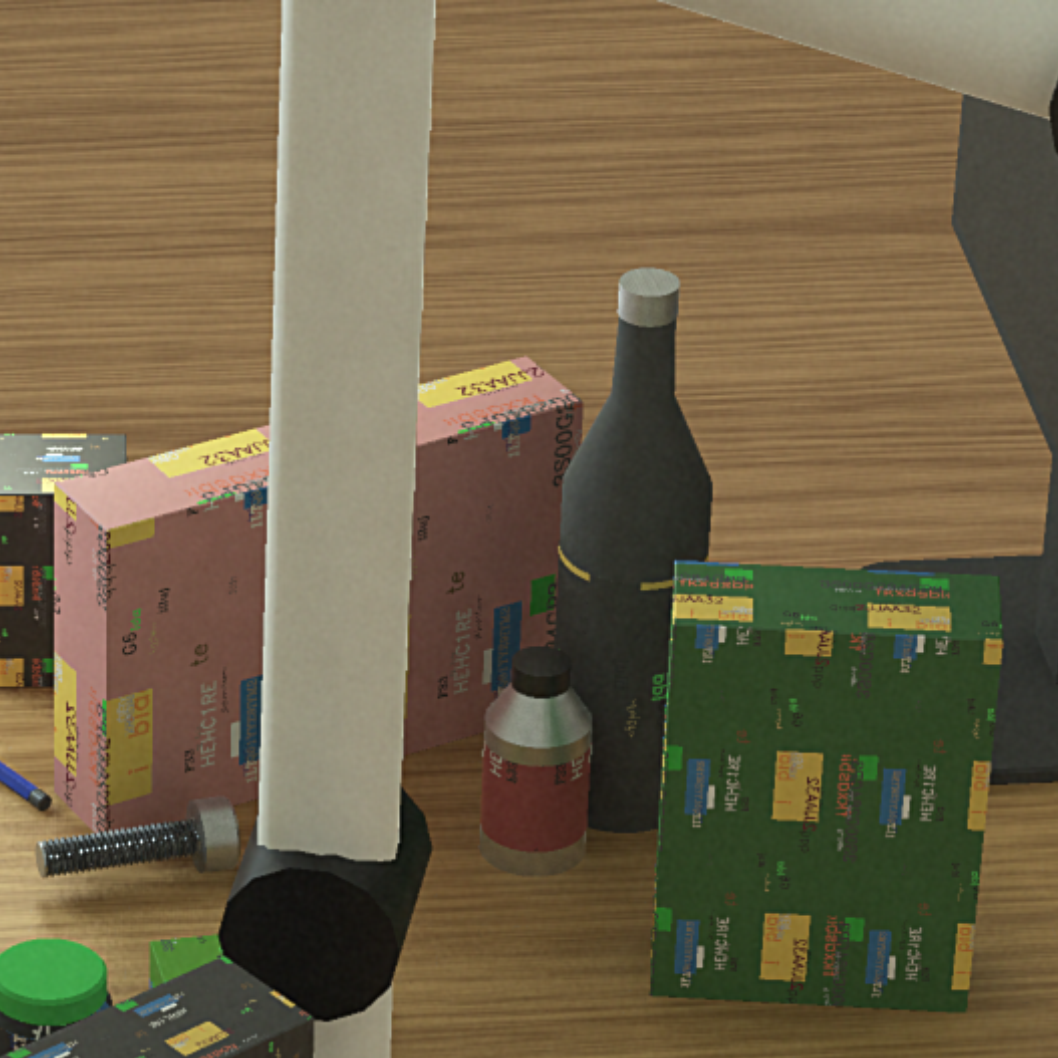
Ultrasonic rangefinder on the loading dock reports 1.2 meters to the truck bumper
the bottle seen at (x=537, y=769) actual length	0.12 meters.
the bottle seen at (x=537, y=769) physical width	0.05 meters.
